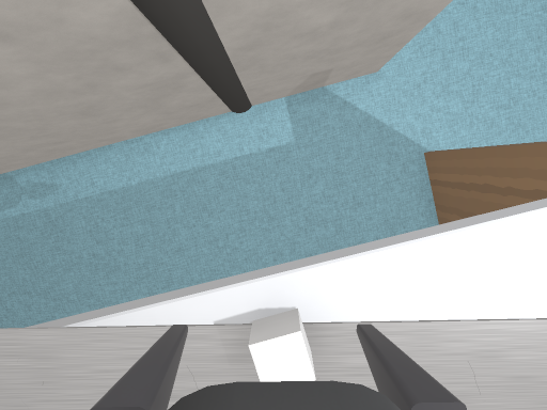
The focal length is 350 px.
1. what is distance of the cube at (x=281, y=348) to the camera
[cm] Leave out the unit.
24
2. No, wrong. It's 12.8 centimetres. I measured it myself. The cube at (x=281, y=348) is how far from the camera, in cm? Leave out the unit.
12.8
